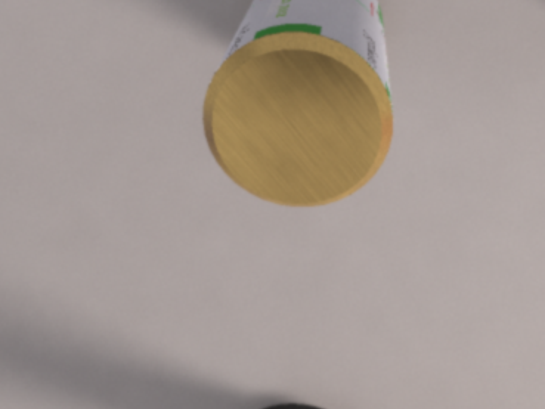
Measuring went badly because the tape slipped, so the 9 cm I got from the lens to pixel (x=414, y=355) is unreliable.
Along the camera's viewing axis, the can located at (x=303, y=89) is 21 cm out.
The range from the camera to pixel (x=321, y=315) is 42 cm.
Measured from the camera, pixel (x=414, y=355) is 43 cm away.
